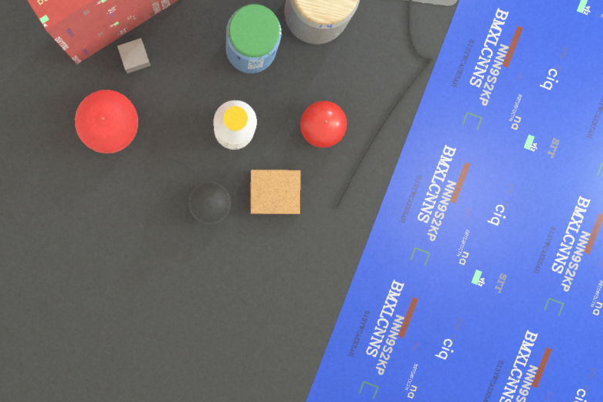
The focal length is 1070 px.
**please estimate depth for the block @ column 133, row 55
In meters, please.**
1.43m or so.

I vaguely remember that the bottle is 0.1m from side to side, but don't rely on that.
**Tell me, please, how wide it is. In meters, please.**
About 0.05m across.

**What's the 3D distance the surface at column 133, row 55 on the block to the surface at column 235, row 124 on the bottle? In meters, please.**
Close to 0.21m.

